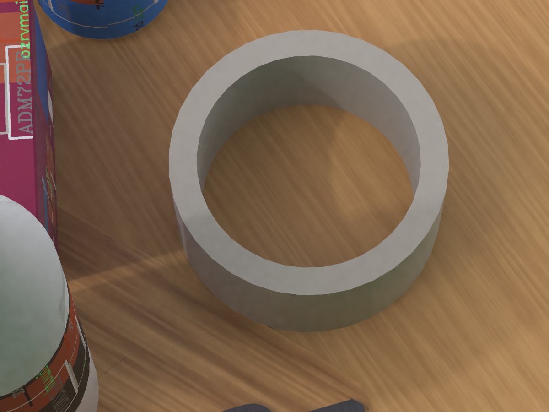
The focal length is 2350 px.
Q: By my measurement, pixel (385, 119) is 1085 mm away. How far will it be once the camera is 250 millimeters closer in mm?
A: It works out to 835 millimeters.
